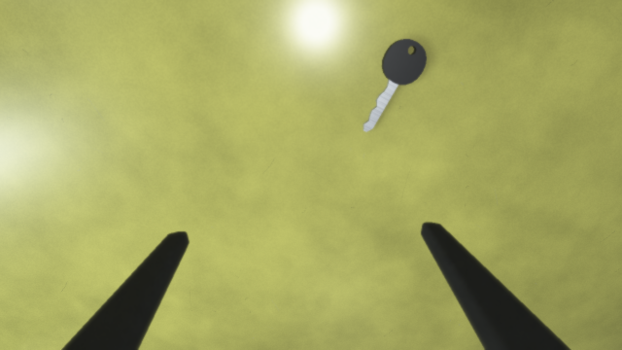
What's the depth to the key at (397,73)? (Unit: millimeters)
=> 147
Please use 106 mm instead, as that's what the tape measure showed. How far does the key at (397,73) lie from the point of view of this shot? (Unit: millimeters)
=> 106
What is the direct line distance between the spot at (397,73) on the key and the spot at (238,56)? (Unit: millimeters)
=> 56
